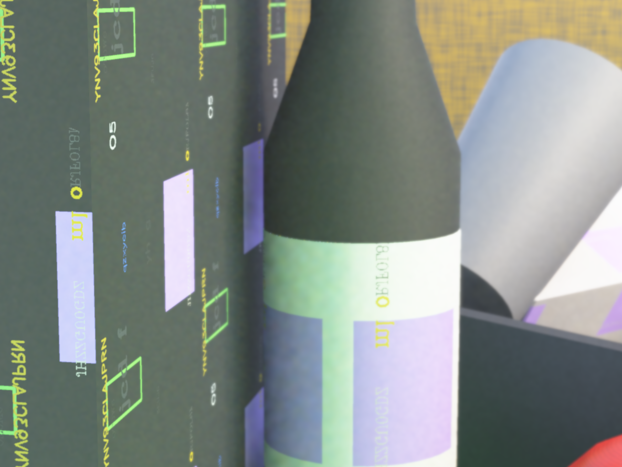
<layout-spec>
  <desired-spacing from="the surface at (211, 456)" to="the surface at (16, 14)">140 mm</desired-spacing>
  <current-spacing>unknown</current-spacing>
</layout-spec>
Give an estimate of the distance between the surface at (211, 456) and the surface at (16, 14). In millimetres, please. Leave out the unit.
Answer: 157
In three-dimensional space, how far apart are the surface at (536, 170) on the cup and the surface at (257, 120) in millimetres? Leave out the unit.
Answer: 160
